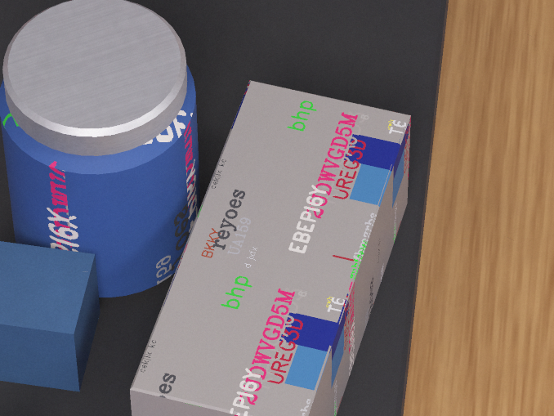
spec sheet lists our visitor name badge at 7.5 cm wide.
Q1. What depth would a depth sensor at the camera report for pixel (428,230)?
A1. Around 210.7 cm.

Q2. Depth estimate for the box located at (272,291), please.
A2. Around 111.9 cm.

